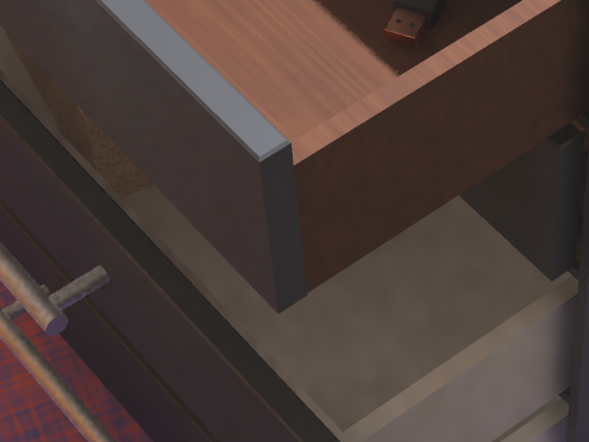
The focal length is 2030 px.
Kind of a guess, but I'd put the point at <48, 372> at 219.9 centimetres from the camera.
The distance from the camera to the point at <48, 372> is 103 centimetres.
